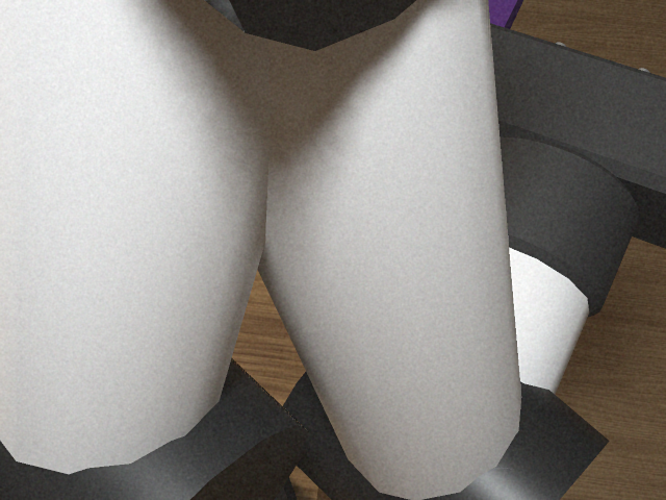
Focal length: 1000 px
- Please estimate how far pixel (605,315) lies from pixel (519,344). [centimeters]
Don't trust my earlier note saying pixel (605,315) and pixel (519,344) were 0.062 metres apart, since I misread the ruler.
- Around 105.8 centimeters.
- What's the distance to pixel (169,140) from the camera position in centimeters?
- 16.3 centimeters, roughly.
